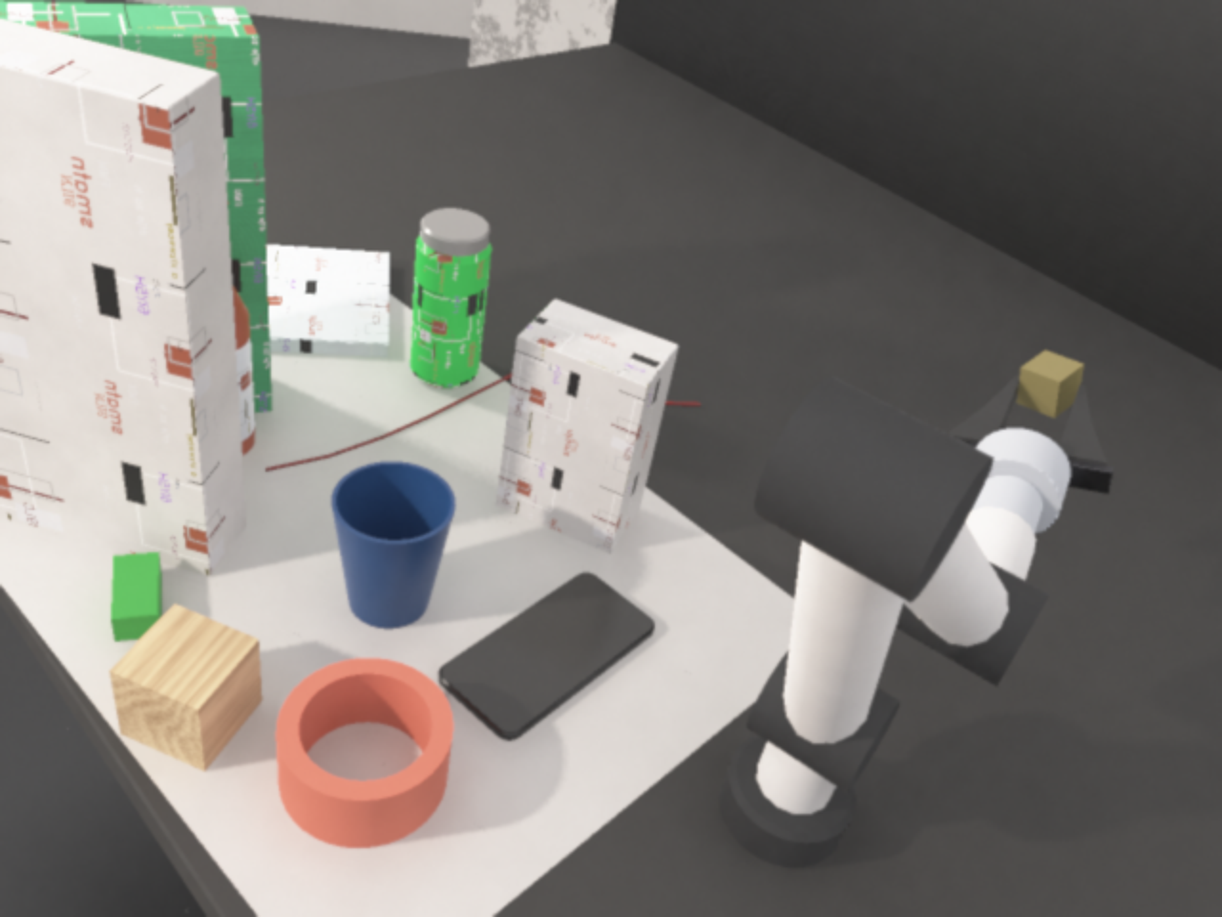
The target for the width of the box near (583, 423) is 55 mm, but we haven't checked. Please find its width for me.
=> 110 mm
